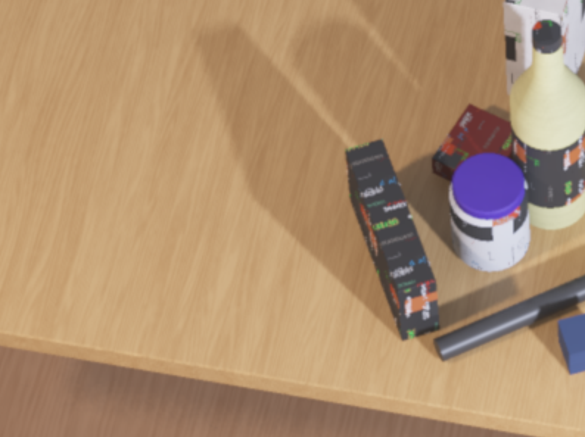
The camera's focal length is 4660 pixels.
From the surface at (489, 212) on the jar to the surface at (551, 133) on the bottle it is 0.1 meters.
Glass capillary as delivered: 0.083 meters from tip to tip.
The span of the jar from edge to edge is 0.08 meters.
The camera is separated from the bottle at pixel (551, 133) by 4.54 meters.
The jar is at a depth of 4.58 meters.
